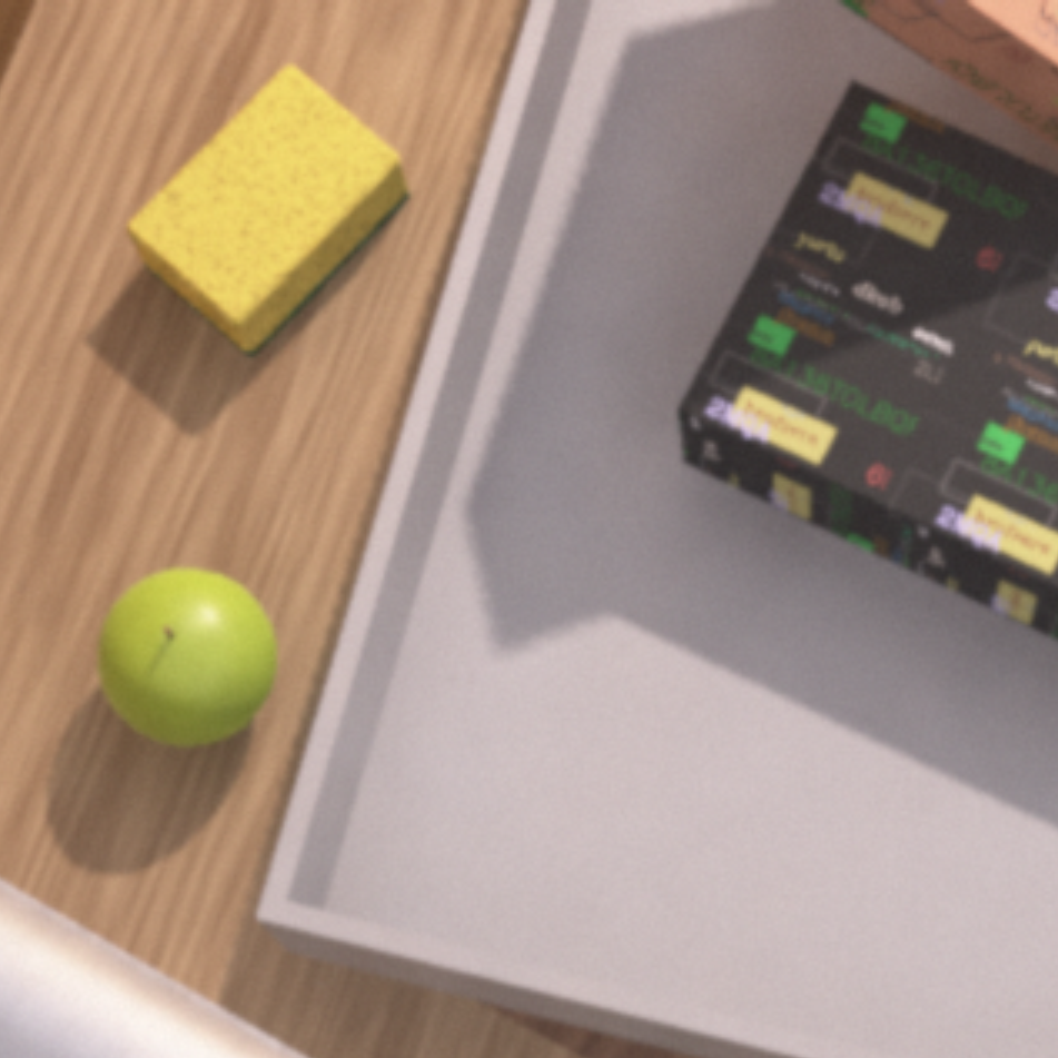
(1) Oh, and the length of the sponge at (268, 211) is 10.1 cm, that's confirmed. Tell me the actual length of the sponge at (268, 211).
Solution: 10.1 cm
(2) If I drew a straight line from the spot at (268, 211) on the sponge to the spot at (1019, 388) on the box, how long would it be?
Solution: 31 cm
